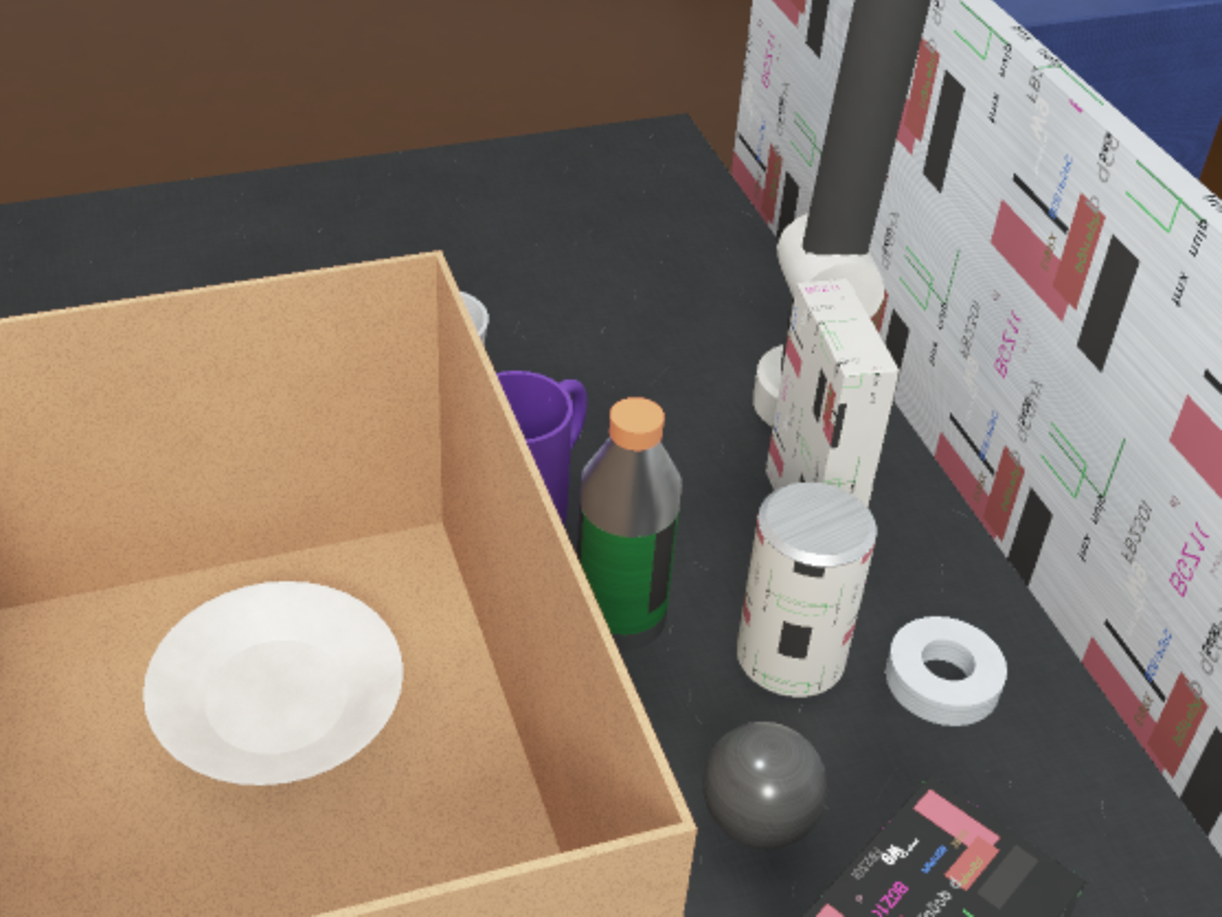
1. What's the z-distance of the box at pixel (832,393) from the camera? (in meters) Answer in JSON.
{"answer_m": 0.908}
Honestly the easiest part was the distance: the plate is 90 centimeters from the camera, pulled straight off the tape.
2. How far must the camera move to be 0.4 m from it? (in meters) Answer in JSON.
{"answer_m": 0.5}
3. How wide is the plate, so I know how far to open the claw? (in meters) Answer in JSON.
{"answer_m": 0.147}
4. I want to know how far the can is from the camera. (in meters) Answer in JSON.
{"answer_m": 0.843}
